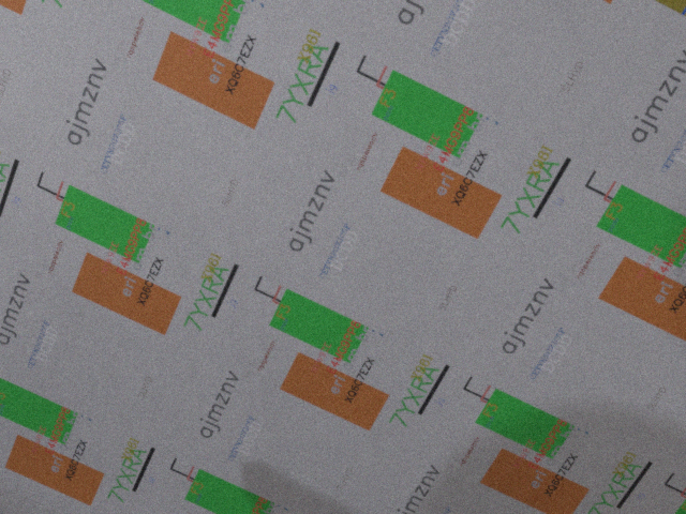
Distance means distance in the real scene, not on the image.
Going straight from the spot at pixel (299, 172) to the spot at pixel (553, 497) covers 93 mm.
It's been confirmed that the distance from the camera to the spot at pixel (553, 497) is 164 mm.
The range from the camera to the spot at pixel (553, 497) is 164 mm.
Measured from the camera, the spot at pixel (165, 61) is 143 mm away.
